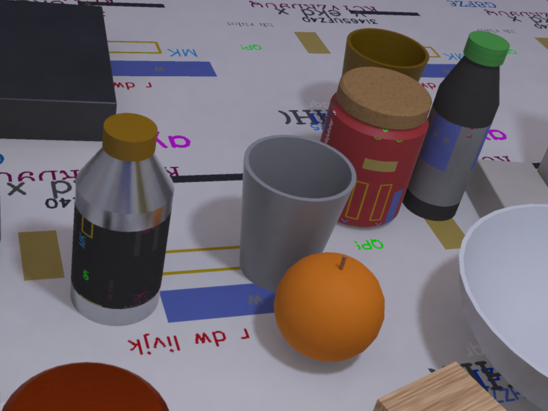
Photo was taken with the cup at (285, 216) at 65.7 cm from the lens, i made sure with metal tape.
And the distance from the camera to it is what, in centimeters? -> 65.7 centimetres.
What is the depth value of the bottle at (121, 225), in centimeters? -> 59.1 centimetres.
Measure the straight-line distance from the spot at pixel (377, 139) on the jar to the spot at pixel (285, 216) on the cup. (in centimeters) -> 14 centimetres.
